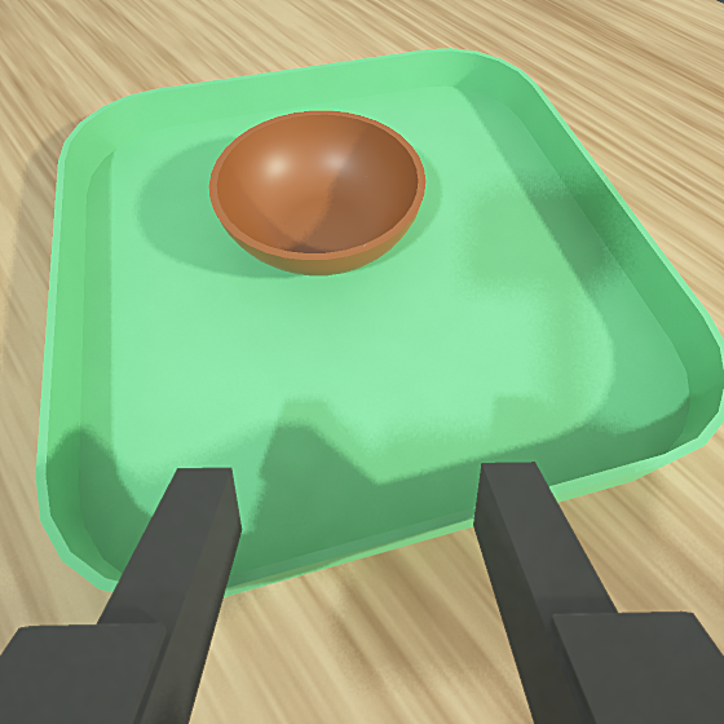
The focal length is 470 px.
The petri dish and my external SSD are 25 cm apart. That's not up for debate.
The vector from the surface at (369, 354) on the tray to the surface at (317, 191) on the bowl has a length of 8.6 cm.
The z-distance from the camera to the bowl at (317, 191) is 21.3 cm.
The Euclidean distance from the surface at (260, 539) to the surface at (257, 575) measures 2.2 cm.
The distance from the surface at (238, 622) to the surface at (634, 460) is 13.7 cm.
